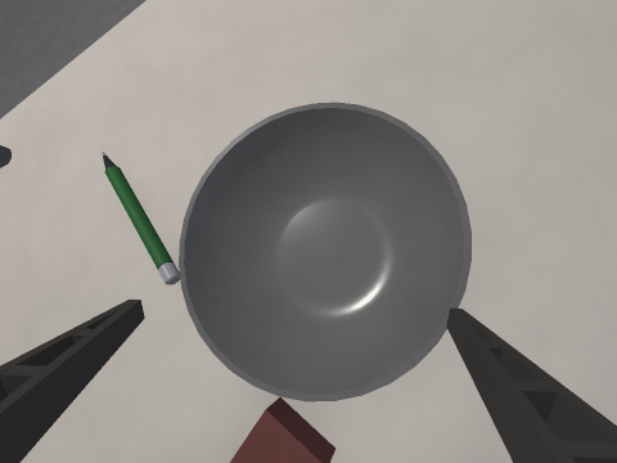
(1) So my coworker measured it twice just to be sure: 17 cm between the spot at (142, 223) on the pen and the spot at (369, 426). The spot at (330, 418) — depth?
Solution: 14.6 cm
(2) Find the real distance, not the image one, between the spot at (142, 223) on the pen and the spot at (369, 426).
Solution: 17 cm
